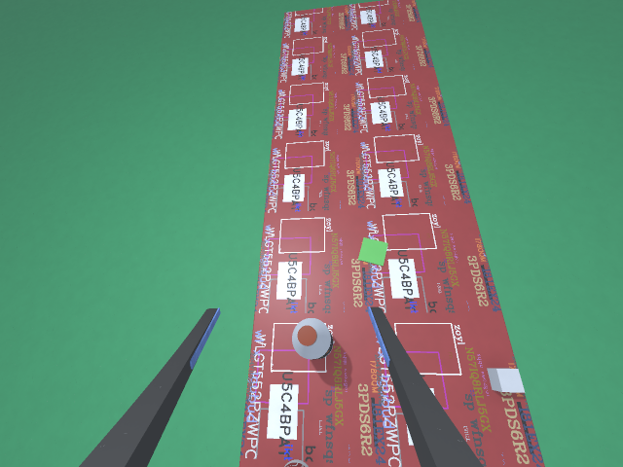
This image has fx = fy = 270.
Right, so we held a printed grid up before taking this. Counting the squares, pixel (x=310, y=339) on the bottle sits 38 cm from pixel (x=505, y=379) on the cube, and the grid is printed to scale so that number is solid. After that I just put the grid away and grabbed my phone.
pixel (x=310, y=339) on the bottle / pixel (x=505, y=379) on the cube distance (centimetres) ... 38
